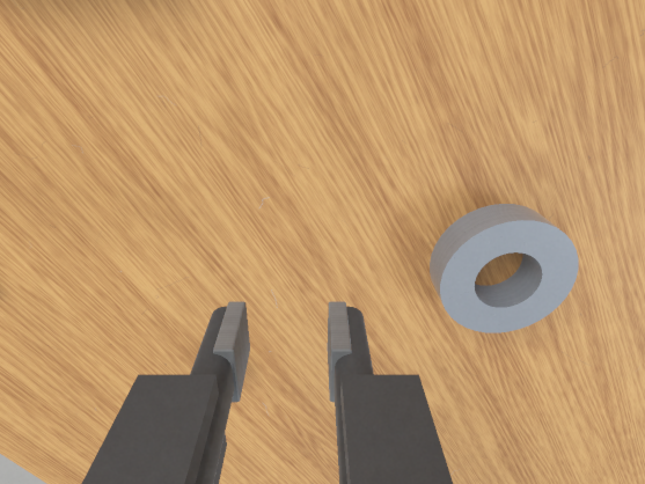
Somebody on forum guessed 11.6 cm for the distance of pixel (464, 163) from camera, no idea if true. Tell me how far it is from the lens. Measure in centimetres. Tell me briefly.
17.9 centimeters, roughly.
